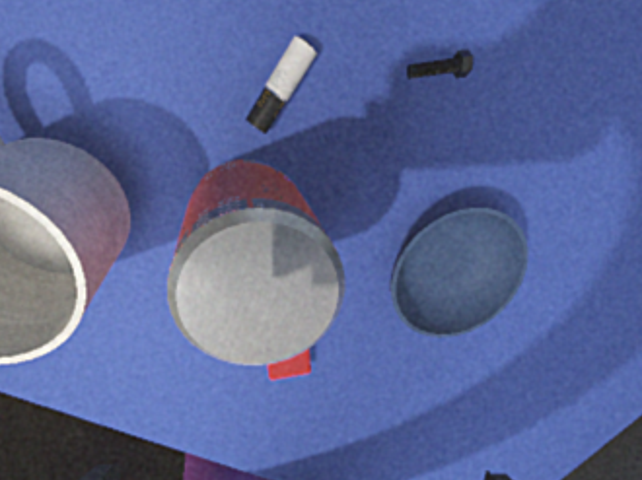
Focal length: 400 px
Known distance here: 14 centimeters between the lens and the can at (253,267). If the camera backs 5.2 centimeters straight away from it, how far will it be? 19.2 centimeters
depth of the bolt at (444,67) 22.3 centimeters
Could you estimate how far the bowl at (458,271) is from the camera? 27.8 centimeters
